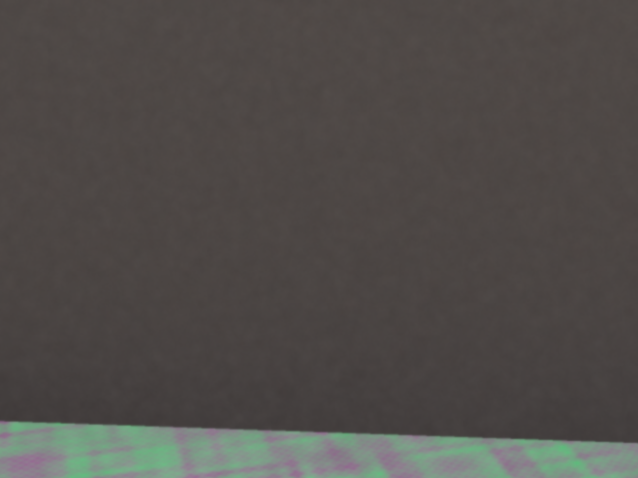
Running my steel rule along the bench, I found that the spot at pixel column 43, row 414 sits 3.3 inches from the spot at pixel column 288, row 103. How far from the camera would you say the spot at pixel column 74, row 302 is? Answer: About 9.4 inches.
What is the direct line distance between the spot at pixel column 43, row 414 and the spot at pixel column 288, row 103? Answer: 3.3 inches.
